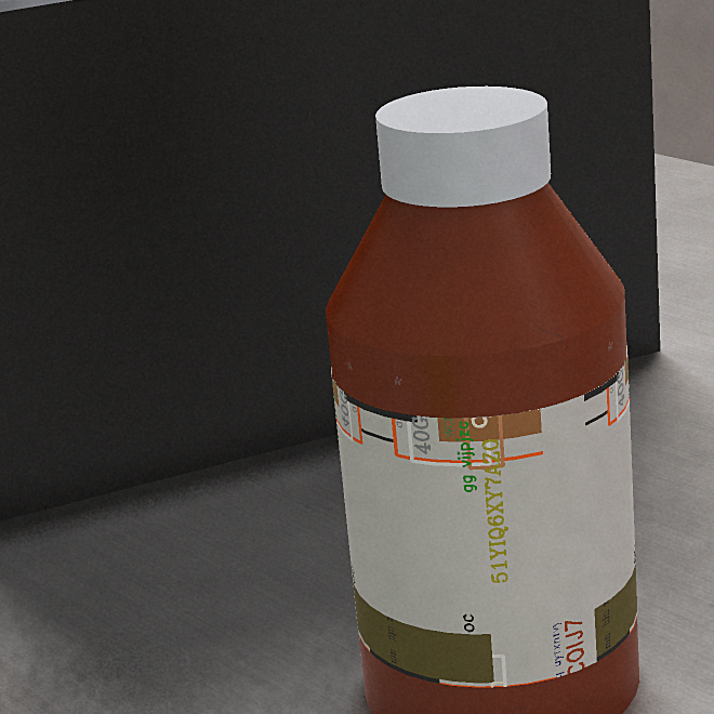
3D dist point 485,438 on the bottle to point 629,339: 20 cm
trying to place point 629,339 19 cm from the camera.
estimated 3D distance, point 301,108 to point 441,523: 15.6 cm
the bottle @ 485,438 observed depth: 33.7 cm
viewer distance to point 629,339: 52.9 cm
